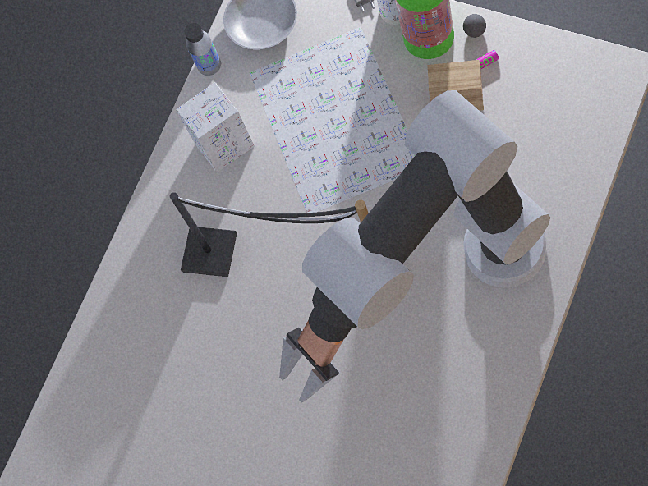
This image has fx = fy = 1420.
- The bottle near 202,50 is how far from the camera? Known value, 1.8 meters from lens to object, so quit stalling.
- 1.8 meters
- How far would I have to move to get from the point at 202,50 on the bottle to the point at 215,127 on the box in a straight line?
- 0.14 meters
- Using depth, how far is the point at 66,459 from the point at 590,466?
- 0.82 meters
